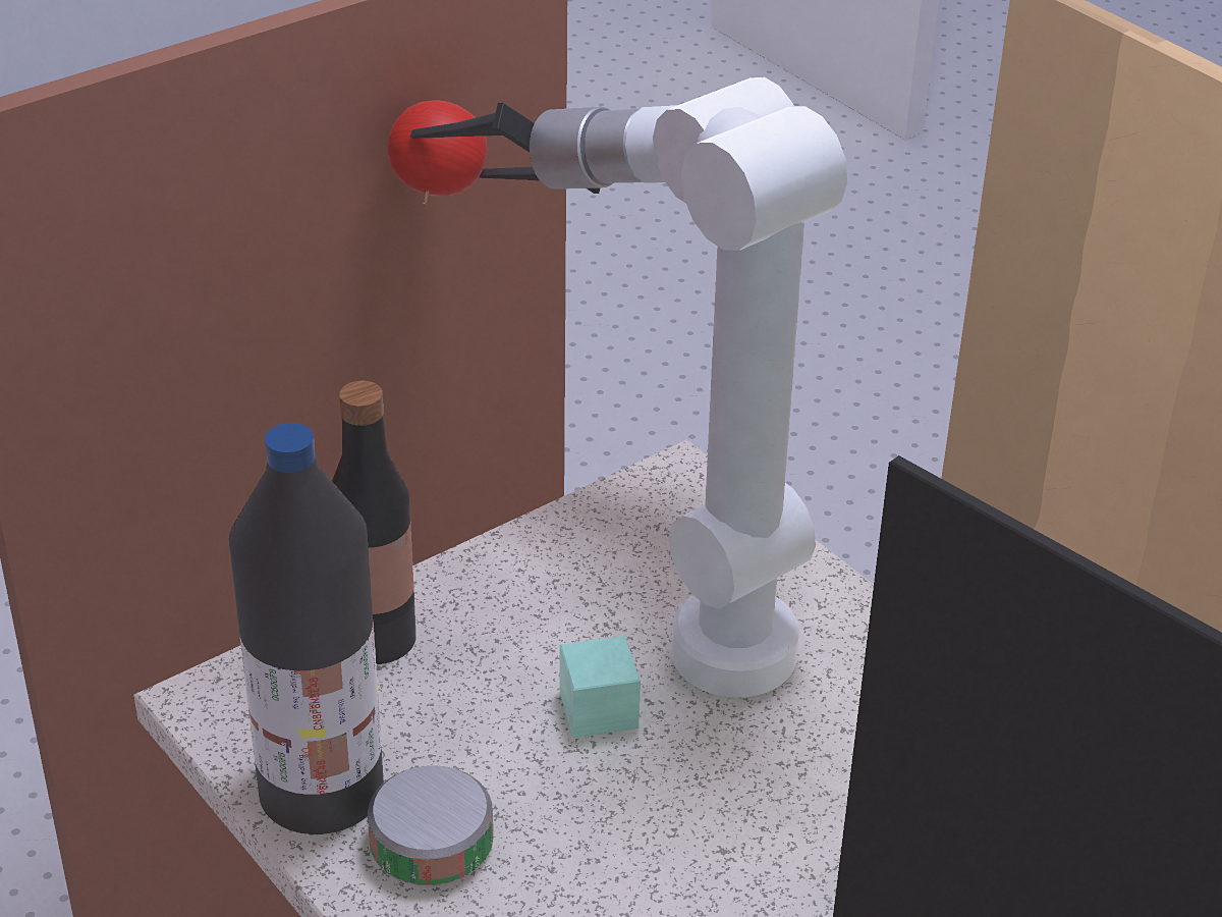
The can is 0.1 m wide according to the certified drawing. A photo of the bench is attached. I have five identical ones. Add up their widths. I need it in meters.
It works out to 0.5 m.
